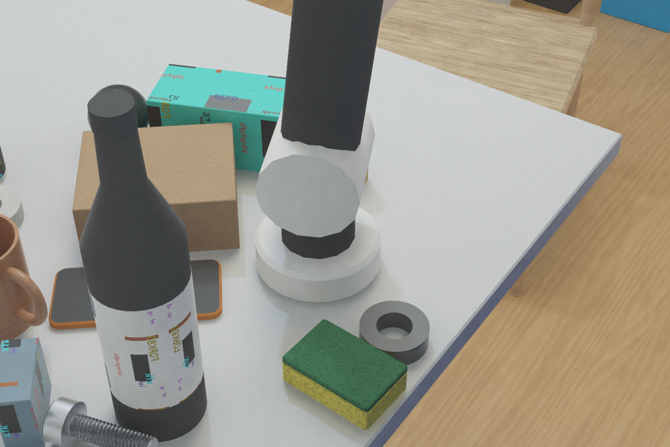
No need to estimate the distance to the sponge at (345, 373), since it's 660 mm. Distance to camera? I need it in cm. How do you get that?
Depth = 66.0 cm (from the question)
No estimate is needed, so the answer is 66.0 cm.
